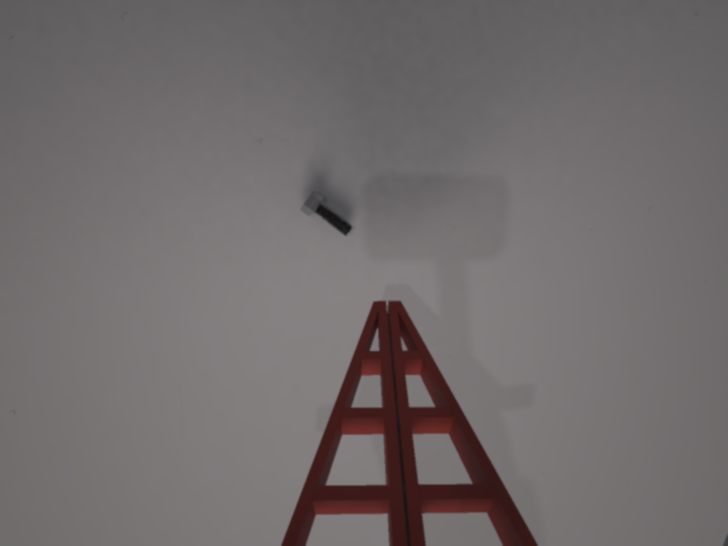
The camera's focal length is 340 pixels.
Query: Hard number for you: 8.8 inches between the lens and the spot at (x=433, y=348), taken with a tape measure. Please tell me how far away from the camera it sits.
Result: The spot at (x=433, y=348) sits 8.8 inches from the camera.
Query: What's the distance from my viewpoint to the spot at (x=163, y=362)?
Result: Seen from the camera, the spot at (x=163, y=362) lies at a depth of 7.5 inches.
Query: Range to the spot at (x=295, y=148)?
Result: The camera sees the spot at (x=295, y=148) at a depth of 7.4 inches.
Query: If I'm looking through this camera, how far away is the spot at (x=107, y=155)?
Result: The z-distance from the camera to the spot at (x=107, y=155) is 6.8 inches.
